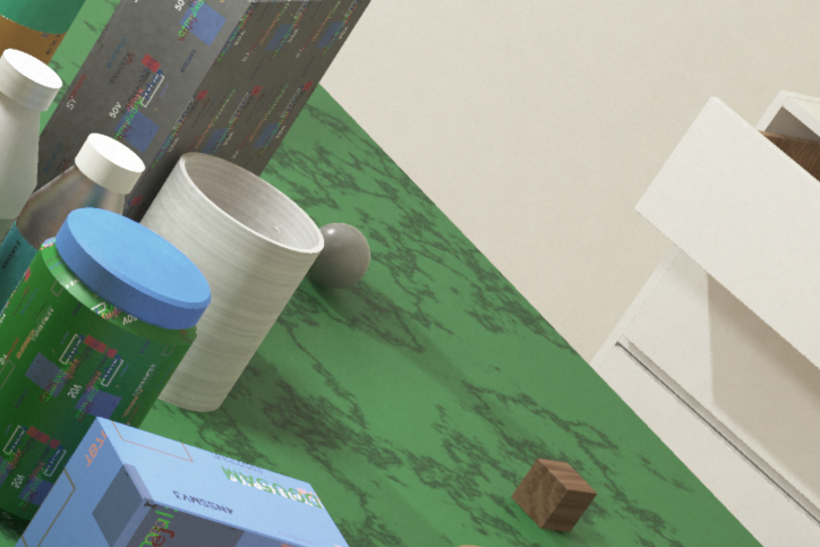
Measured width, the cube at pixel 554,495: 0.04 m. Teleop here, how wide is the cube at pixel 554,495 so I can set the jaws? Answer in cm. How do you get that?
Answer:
Actual size ≈ 4.0 cm, as given
There's nothing to calculate: the width is 4.0 cm.
